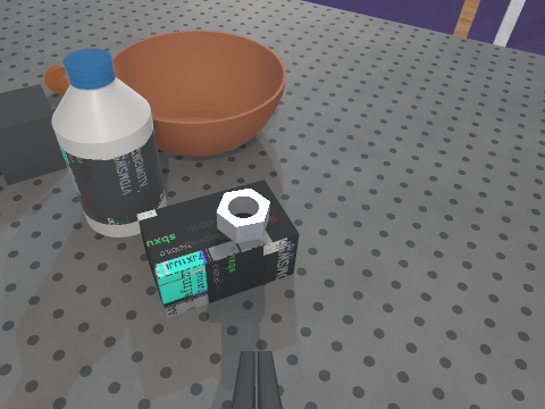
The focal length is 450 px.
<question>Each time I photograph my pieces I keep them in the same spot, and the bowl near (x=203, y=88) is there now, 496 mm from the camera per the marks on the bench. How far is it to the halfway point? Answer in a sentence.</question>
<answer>That would be 248 mm.</answer>
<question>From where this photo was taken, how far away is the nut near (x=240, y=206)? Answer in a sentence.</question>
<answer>That's 316 mm.</answer>
